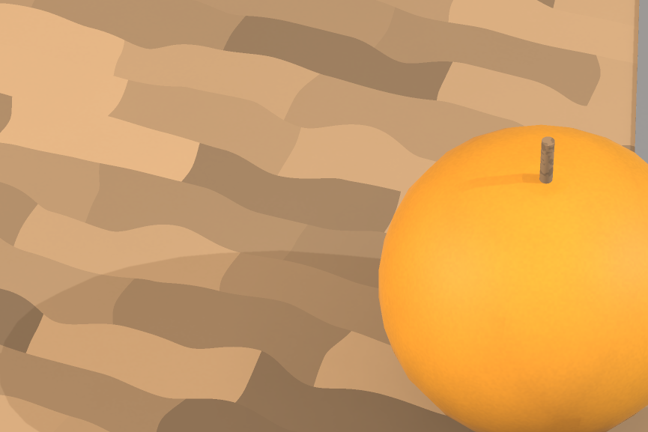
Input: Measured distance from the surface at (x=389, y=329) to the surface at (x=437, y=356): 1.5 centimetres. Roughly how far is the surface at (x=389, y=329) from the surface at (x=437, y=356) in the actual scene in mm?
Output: A string stretched from the surface at (x=389, y=329) to the surface at (x=437, y=356) would measure 15mm.
